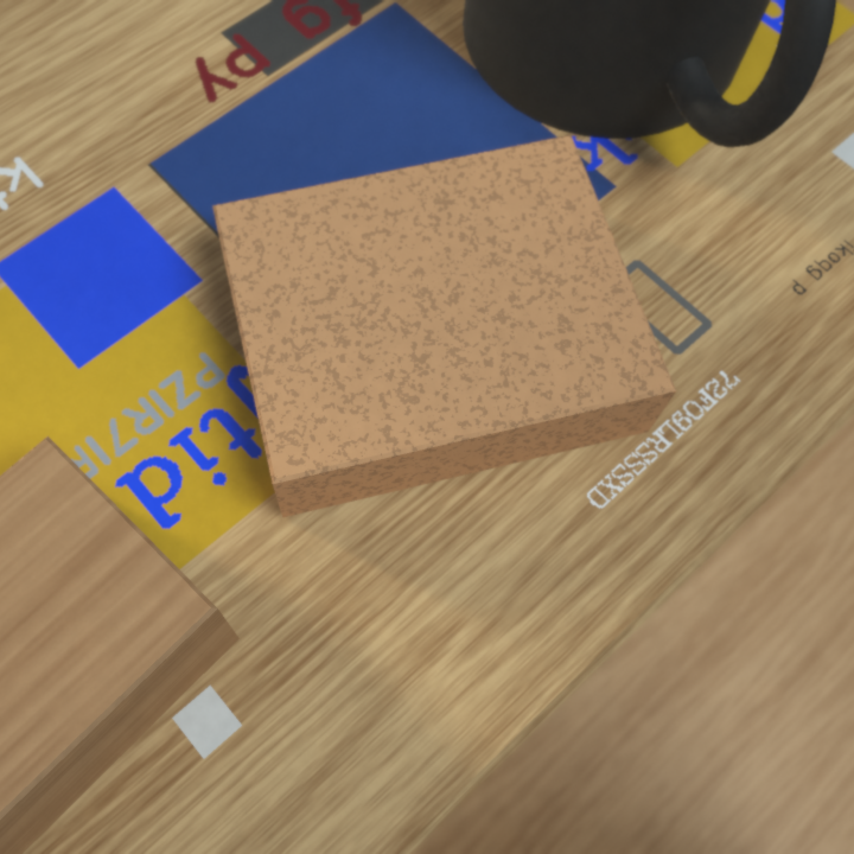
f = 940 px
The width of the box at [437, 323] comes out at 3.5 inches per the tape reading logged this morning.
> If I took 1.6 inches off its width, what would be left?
Going by the figure you gave, it's 1.9 inches.
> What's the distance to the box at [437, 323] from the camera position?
Depth: 8.2 inches.
